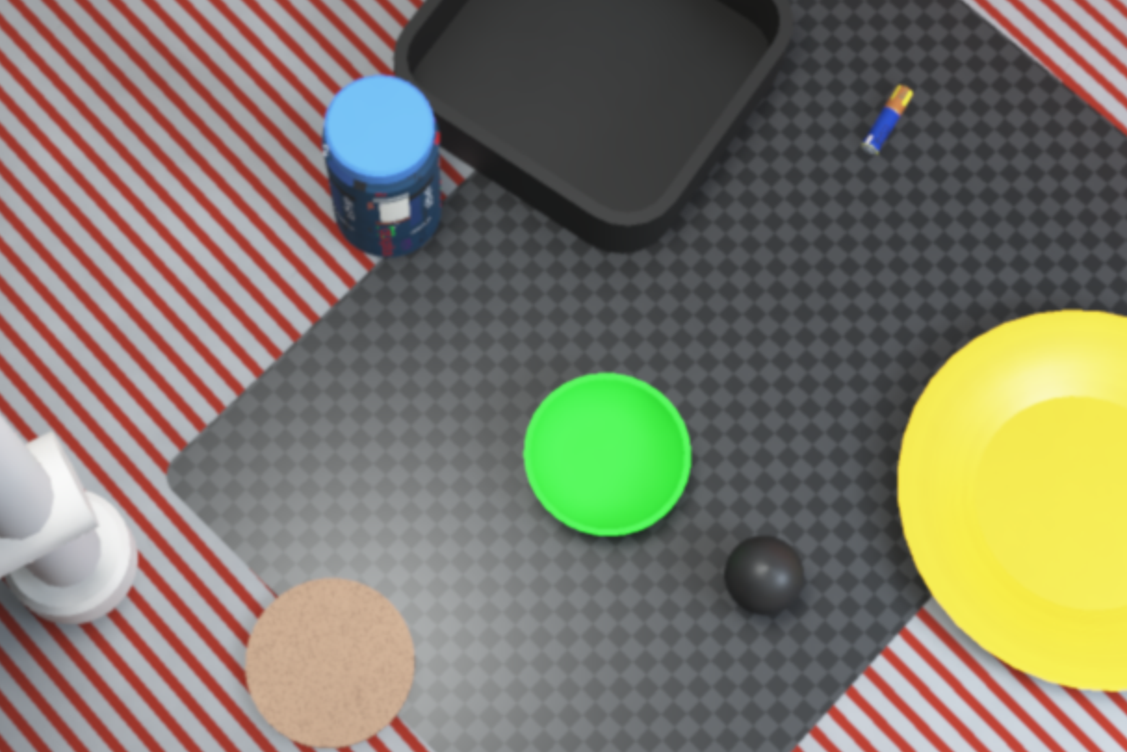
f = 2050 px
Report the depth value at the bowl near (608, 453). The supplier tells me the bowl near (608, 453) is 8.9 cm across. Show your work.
Physical span ≈ 8.9 cm (as stated)
Edge pixels: (549, 397), (663, 511)
Apparent span = √((663 − 549)² + (511 − 397)²) = 161 px
Depth = focal length × physical span / apparent span = 2050 × 8.9 / 161 = 113.3 cm
